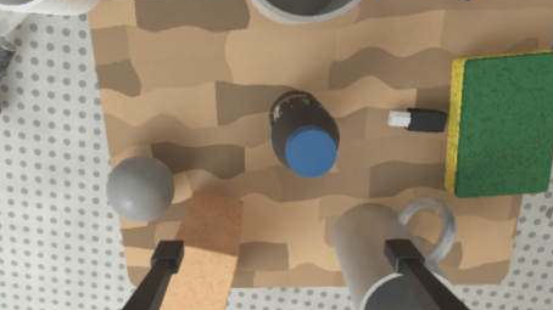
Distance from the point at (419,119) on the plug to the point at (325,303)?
8 in.
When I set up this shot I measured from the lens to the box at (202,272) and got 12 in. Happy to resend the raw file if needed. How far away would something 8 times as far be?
96 in.
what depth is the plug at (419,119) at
14.5 in.
